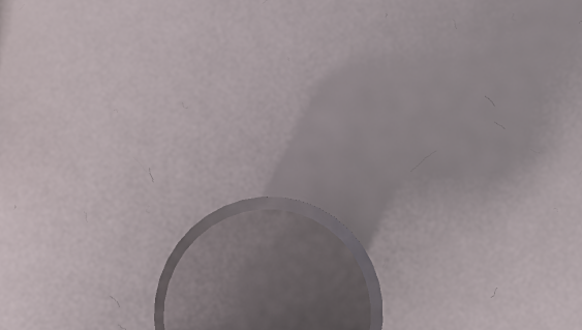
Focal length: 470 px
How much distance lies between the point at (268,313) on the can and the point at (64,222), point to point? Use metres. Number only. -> 0.175
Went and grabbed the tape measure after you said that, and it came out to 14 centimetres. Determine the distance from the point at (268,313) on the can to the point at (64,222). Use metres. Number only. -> 0.14
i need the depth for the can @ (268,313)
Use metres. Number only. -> 0.102
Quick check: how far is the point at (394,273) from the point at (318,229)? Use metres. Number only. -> 0.105
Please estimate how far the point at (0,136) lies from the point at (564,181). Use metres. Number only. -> 0.252
